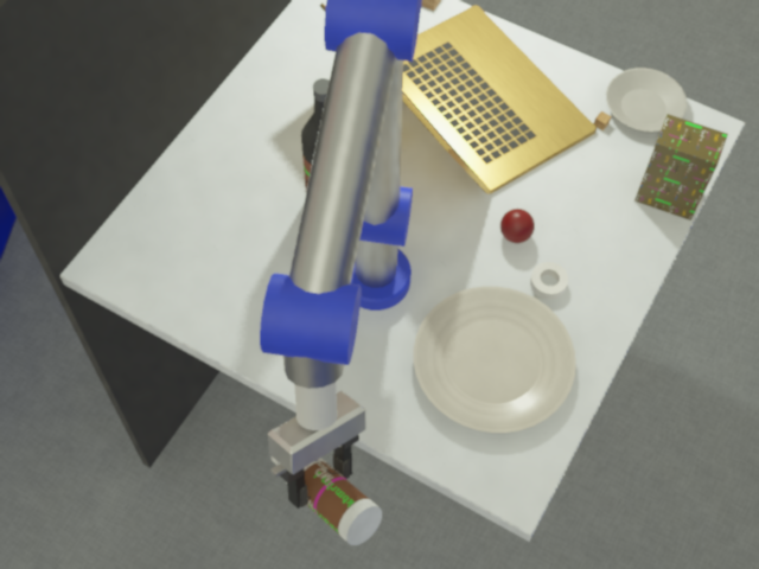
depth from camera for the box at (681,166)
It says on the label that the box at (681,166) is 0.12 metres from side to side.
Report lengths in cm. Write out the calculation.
True span = 12.0 cm (your figure)
Edge pixels: (651, 156), (710, 178)
Span in the image = sqrt((710 - 651)**2 + (178 - 156)**2) = 63 px
Focal length ~ 1070 px
Depth = focal length * true span / span in the image = 1070 * 12.0 / 63 = 203.8 cm
